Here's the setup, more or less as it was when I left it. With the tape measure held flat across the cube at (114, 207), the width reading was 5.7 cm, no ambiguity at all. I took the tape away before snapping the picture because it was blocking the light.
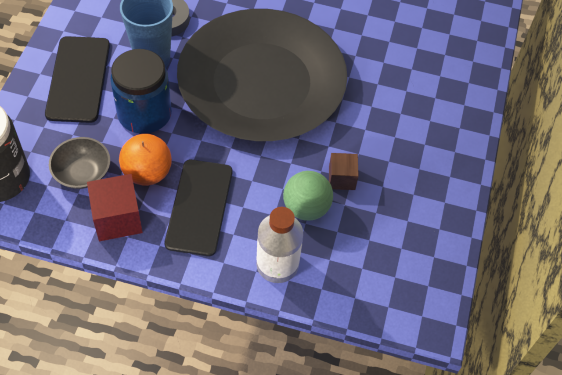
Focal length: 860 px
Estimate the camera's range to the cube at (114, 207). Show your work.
Real size = 5.7 cm (given)
Opposite edges: (91, 211), (136, 203)
Size in pixels = sqrt((136 - 91)^2 + (211 - 203)^2) = 46 px
Distance from the camera = focal length * real size / size in pixels = 860 * 5.7 / 46 = 106.6 cm
